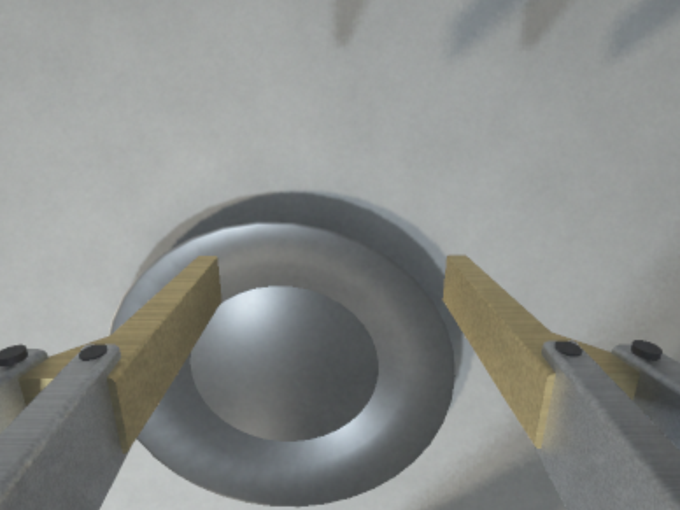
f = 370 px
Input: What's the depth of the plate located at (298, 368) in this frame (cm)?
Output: It's roughly 28.8 centimeters from the lens.
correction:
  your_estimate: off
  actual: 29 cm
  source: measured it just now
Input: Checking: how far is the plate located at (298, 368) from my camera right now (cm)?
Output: 29 centimeters.
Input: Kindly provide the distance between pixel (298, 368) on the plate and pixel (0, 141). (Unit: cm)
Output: 24.9 centimeters
